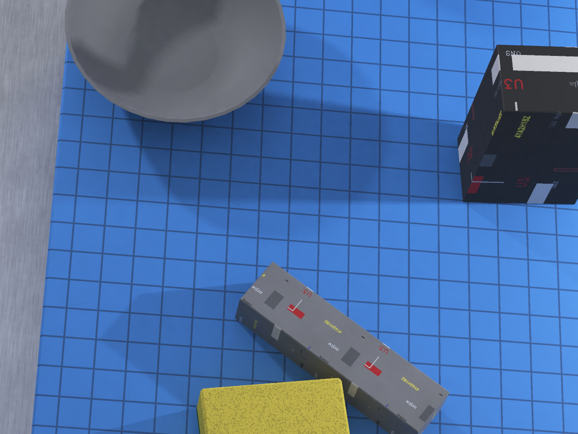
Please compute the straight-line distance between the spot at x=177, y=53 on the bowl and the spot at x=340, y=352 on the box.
1 ft

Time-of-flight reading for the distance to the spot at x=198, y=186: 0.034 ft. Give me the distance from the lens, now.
It looks closer to 5.5 ft, so I'd double-check that 0.034 ft.

